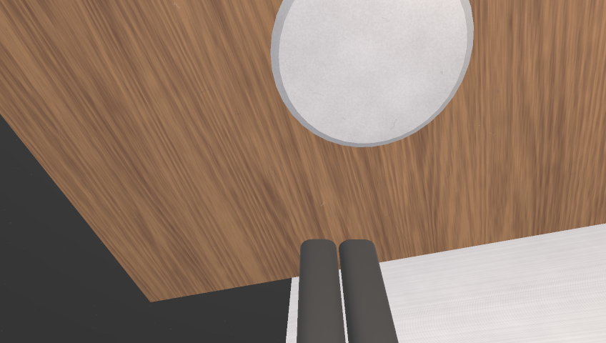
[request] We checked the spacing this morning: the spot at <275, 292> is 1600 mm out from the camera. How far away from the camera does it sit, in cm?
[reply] 160
